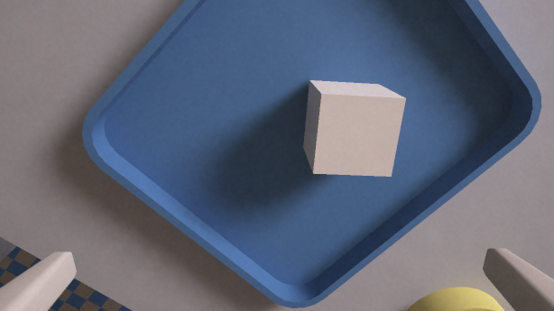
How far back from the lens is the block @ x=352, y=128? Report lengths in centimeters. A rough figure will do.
20
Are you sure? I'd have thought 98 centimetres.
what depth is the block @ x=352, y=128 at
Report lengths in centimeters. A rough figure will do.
20
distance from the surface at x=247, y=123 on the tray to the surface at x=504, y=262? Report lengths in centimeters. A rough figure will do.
18
